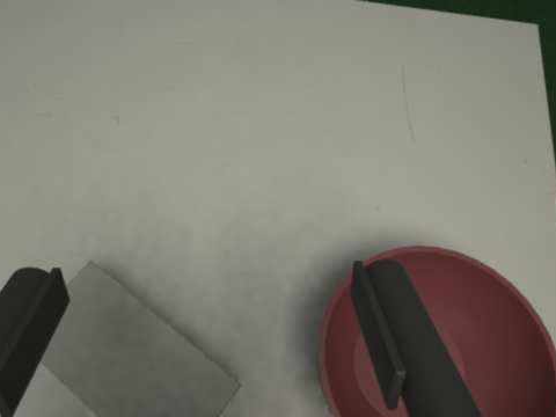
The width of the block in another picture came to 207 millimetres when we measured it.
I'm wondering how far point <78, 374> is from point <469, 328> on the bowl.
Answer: approximately 193 millimetres
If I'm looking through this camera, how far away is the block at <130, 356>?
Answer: approximately 193 millimetres
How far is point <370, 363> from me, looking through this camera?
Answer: approximately 223 millimetres
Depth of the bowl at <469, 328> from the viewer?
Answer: approximately 227 millimetres
